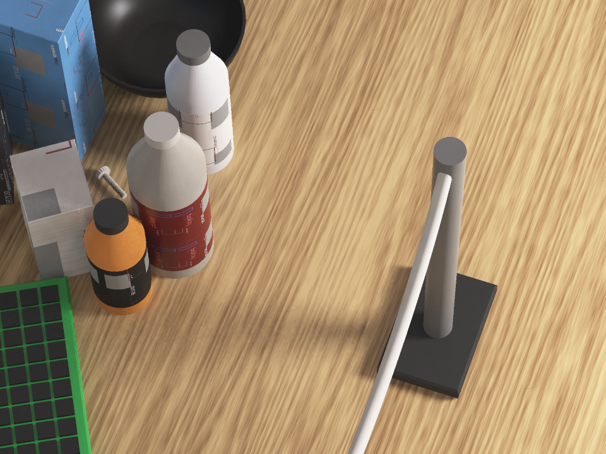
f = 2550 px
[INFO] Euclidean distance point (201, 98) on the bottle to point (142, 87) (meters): 0.12
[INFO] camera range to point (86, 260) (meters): 2.31
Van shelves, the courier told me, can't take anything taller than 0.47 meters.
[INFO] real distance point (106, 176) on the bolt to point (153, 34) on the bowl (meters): 0.16
